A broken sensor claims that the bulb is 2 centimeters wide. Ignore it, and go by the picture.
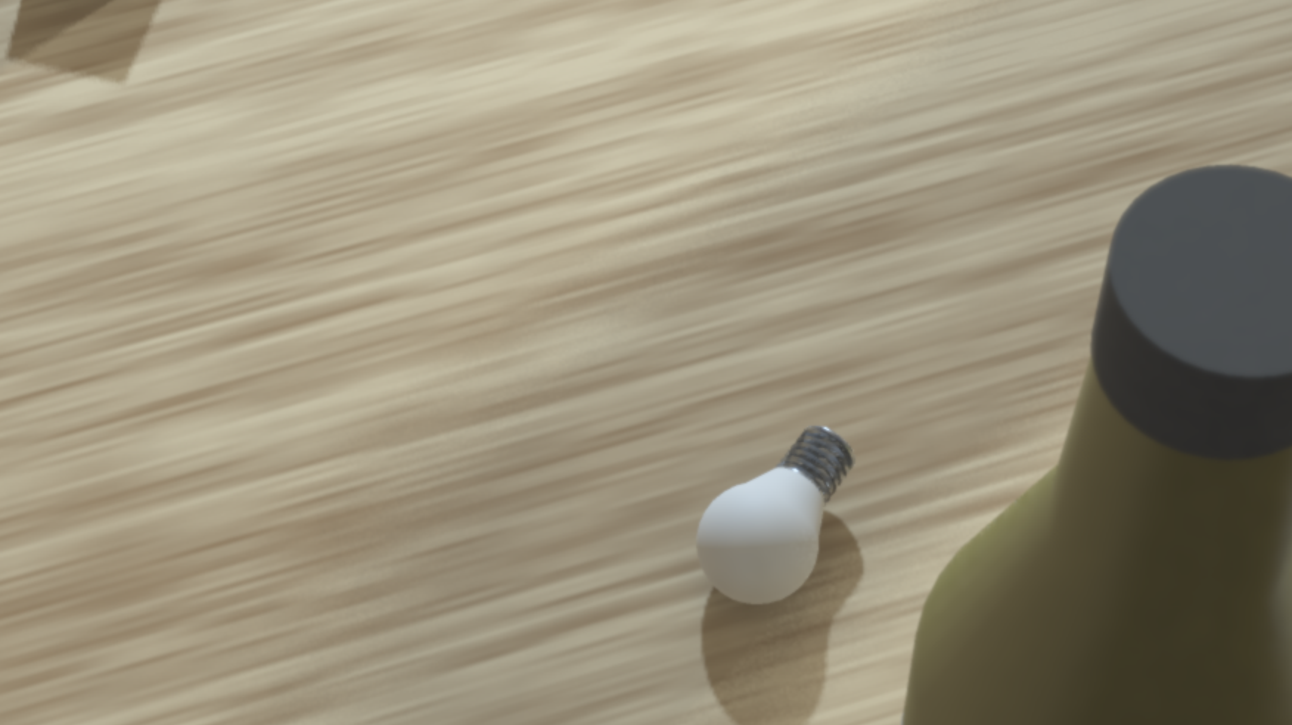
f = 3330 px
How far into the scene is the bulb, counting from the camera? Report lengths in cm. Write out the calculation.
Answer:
Physical size ~ 1.8 cm
Endpoints: (749, 482), (817, 551)
Size in the image = sqrt((817 - 749)**2 + (551 - 482)**2) = 97 px
Depth = focal length * physical size / size in the image = 3330 * 1.8 / 97 = 61.8 cm
